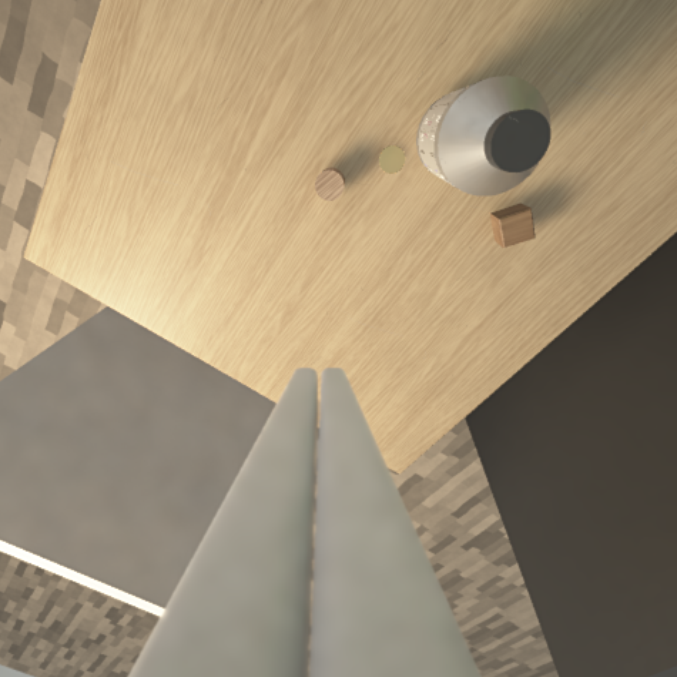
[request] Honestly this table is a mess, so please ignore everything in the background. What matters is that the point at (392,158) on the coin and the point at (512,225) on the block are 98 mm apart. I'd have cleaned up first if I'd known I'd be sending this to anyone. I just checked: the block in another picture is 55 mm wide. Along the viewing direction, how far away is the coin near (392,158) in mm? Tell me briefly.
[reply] The depth is 279 mm.
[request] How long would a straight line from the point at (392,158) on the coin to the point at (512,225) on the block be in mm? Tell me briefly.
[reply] 98 mm
